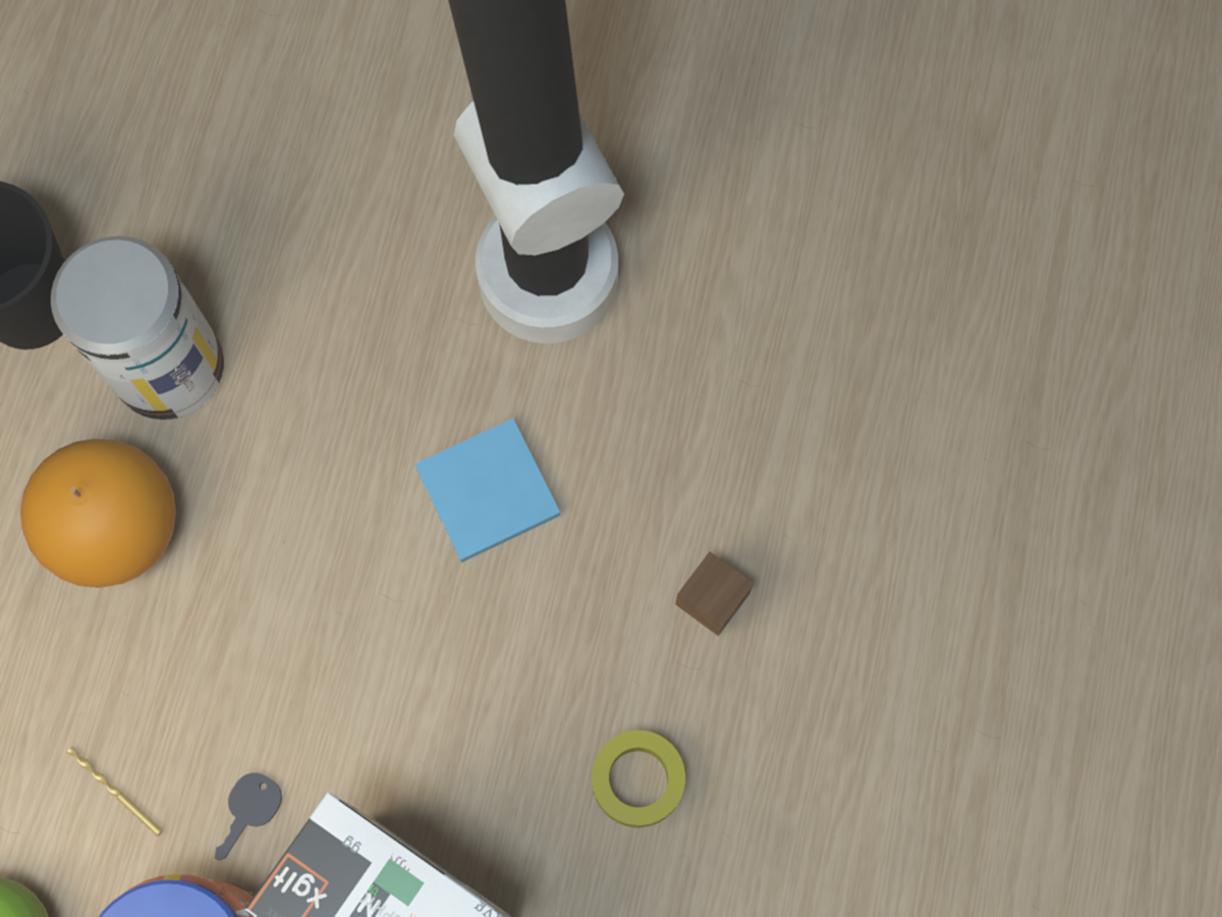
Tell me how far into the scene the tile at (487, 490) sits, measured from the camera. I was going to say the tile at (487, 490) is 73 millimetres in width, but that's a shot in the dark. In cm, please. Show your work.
Actual size: about 6.2 cm
Opposite edges: (437, 513), (536, 466)
Size in pixels = sqrt((536 - 437)^2 + (513 - 466)^2) = 110 px
Focal length: about 1730 px
Distance from the camera = focal length * actual size / size in pixels = 1730 * 6.2 / 110 = 97.5 cm
